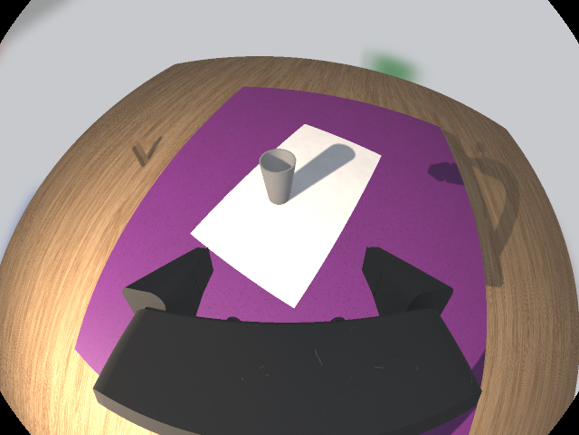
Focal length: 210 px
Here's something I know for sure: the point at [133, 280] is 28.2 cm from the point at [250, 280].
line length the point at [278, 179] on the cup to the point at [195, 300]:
32.7 cm
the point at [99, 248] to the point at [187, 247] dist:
167.3 cm
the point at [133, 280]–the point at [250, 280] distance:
28.2 cm
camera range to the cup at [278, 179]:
40.3 cm
